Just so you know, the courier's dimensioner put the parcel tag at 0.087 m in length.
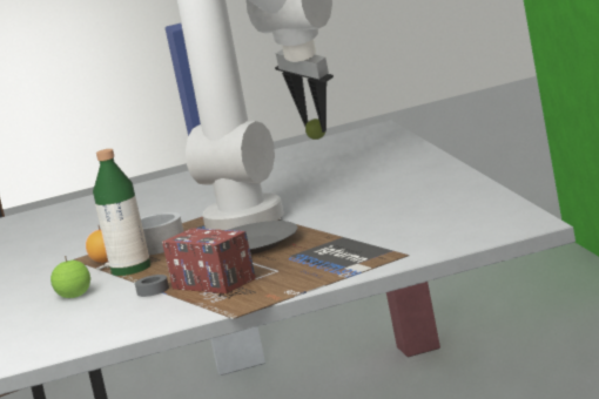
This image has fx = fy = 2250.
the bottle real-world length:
0.2 m
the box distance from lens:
3.6 m
